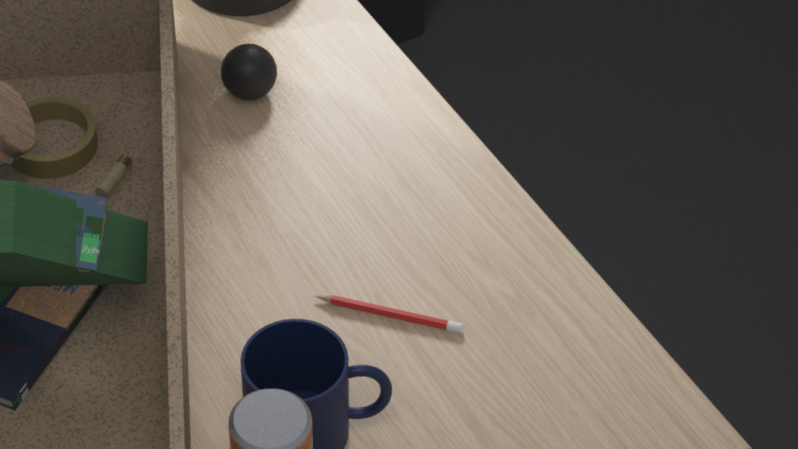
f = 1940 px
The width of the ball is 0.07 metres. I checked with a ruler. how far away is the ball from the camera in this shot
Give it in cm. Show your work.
Physical span = 7.0 cm (as stated)
Endpoints: (221, 71), (276, 71)
Apparent span = 276 - 221 = 55 px
Distance = focal length * physical span / apparent span = 1940 * 7.0 / 55 = 246.9 cm
